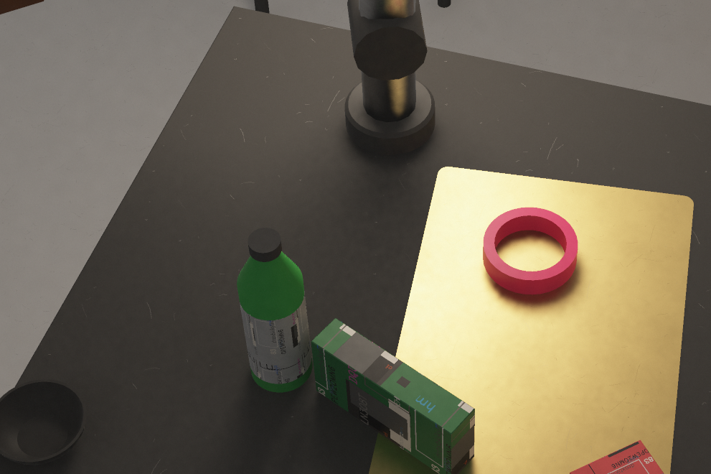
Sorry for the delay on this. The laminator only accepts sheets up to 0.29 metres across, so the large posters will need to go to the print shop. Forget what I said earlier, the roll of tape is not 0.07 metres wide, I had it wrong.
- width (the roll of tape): 0.1 metres
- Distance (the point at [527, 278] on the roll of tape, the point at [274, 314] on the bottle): 0.29 metres
